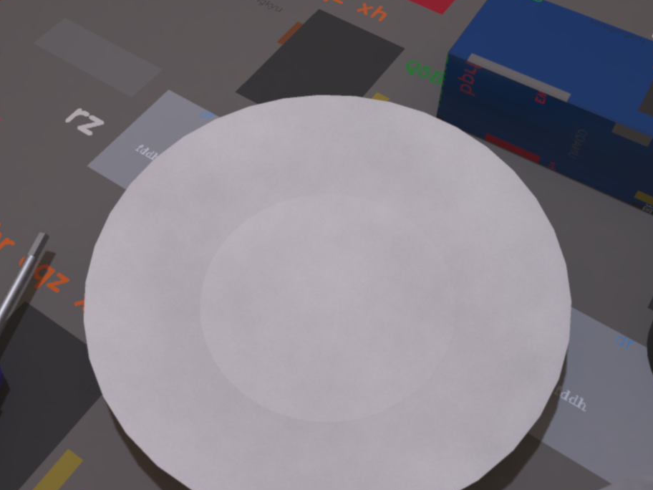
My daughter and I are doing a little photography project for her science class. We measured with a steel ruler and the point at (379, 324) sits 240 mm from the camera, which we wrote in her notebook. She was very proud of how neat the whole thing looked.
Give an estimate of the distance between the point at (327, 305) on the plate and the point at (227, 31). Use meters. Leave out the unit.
0.142
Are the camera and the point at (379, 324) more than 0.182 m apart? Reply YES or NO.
YES
